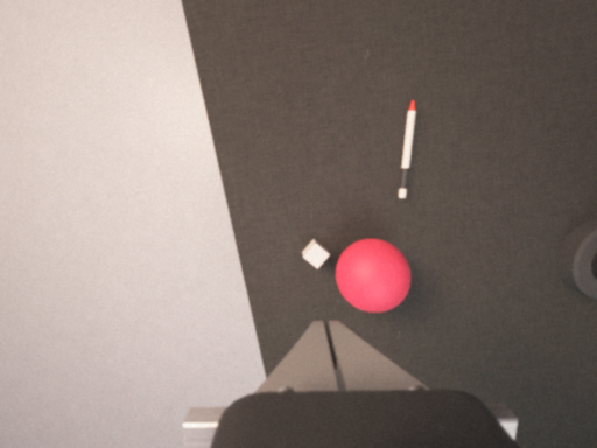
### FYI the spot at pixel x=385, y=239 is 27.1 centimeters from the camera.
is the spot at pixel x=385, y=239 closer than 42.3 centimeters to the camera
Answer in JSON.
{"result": true}

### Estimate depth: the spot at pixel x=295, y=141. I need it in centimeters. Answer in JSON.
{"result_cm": 25}

